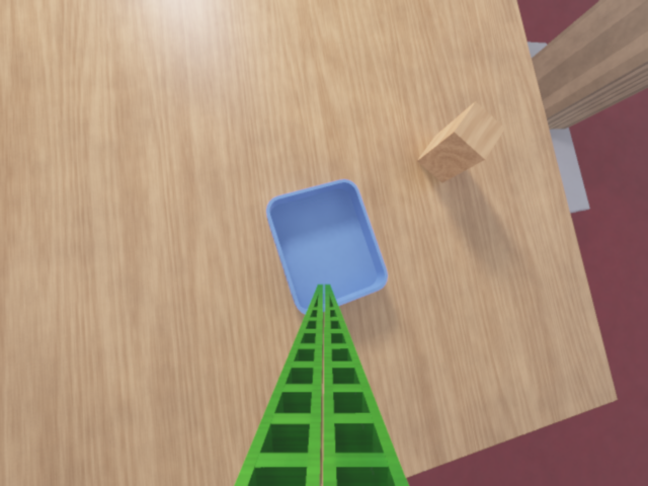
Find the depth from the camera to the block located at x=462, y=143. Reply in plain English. 0.221 meters.
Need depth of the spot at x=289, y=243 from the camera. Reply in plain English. It's roughly 0.229 meters from the lens.
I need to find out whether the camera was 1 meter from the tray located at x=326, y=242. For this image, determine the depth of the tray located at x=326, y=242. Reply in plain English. Close to 0.237 meters.
